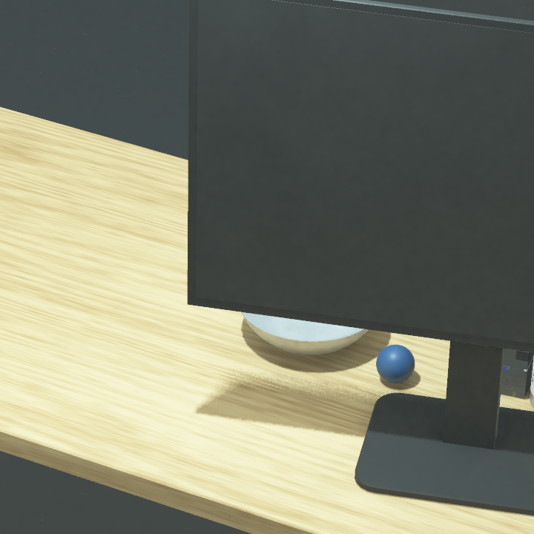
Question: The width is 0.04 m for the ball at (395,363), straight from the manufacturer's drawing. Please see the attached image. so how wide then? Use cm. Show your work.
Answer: Real span ≈ 4.0 cm (your figure)
There's nothing to calculate: the width is 4.0 cm.
